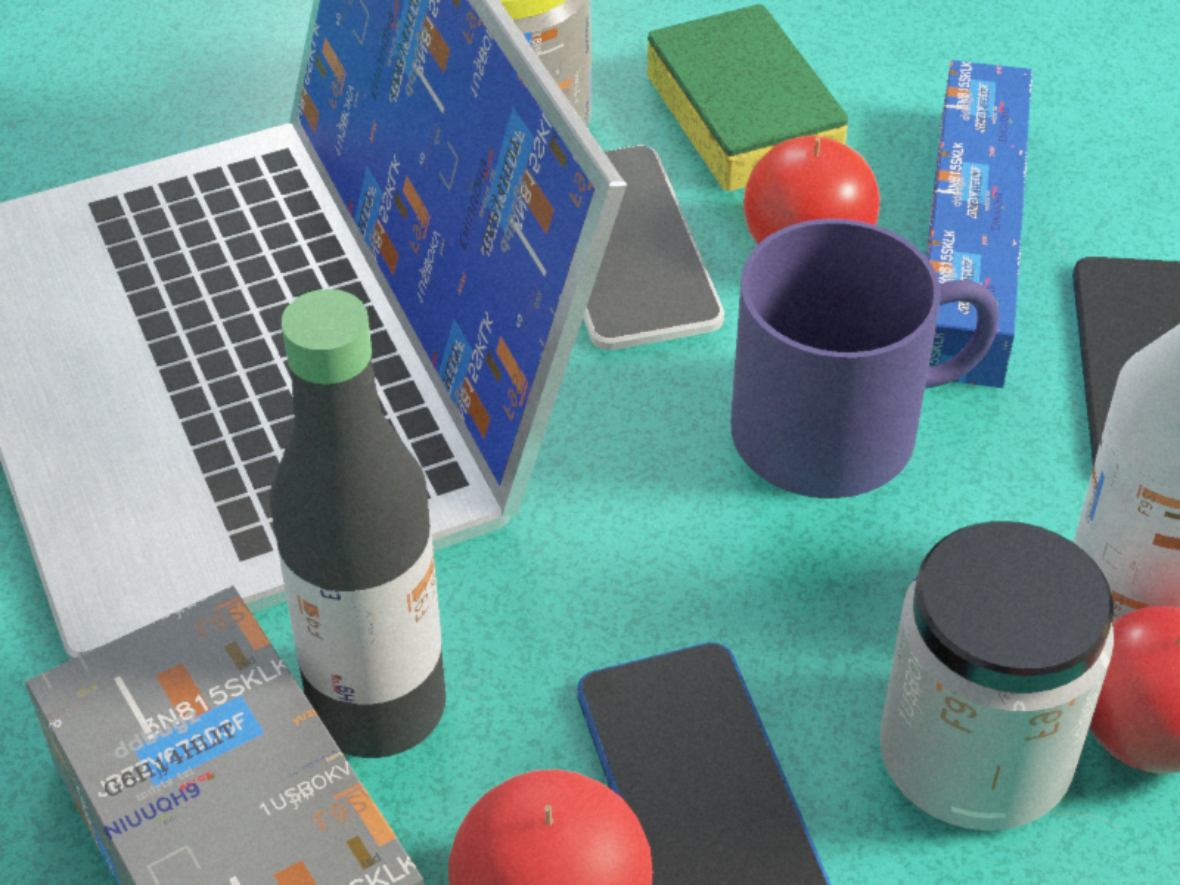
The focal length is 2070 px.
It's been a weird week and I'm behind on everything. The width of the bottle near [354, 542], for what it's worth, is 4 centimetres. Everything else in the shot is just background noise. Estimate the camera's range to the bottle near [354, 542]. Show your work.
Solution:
True span ≈ 4.0 cm, as given
Endpoints: (275, 530), (428, 516)
Span in the image = √((428 − 275)² + (530 − 516)²) = 154 px
Depth = focal length × true span / span in the image = 2070 × 4.0 / 154 = 53.8 cm
